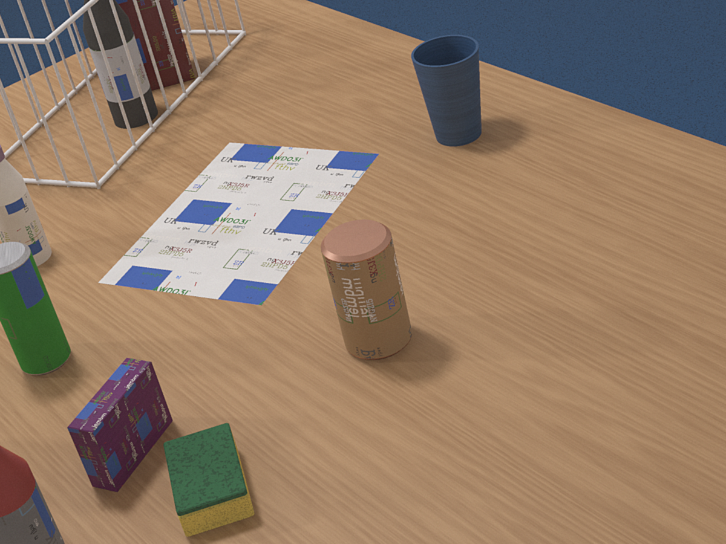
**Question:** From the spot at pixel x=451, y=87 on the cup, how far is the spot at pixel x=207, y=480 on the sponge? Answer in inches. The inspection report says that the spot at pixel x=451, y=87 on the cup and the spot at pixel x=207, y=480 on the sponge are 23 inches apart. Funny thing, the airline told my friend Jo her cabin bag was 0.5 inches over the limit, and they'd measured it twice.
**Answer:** 23 inches

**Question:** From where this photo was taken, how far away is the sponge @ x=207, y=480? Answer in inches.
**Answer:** 43.5 inches

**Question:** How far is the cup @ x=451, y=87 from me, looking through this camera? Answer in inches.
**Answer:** 58.3 inches

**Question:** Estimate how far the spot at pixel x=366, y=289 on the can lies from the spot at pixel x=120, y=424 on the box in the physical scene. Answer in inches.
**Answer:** 9.8 inches

